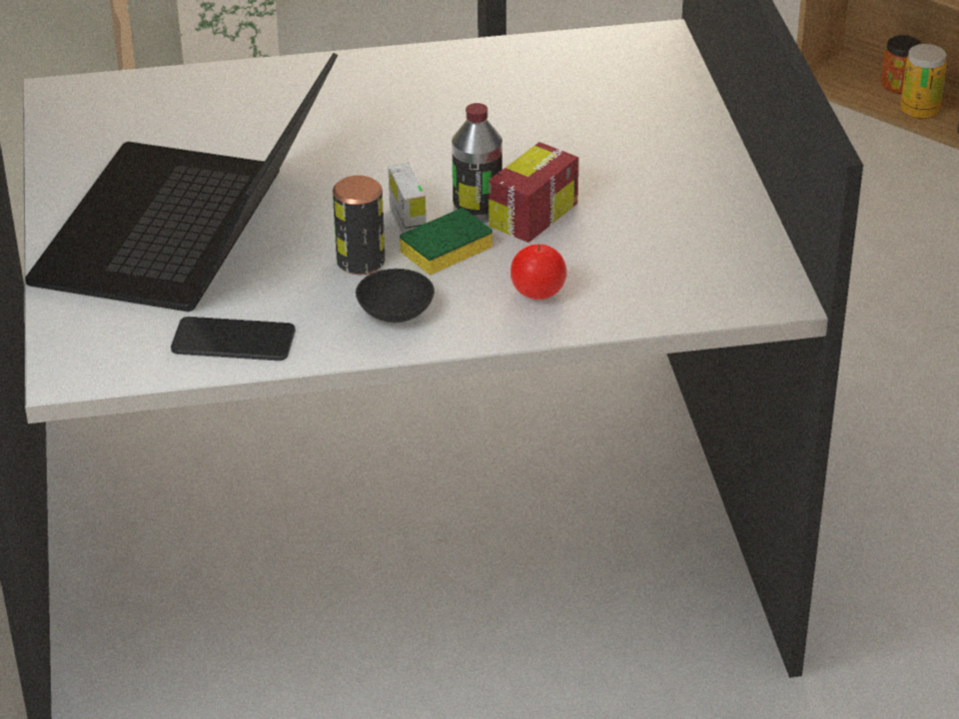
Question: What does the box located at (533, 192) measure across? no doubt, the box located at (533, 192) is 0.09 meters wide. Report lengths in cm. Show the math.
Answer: True span ≈ 9.0 cm, as given
Answer: 9.0 cm
